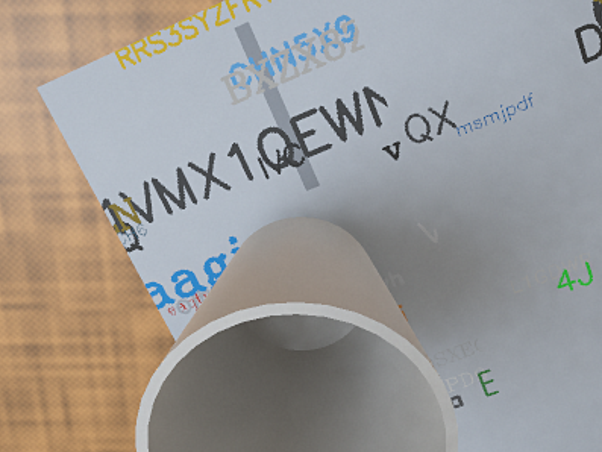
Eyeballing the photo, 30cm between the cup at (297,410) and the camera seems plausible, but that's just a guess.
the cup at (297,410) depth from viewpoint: 24.2cm
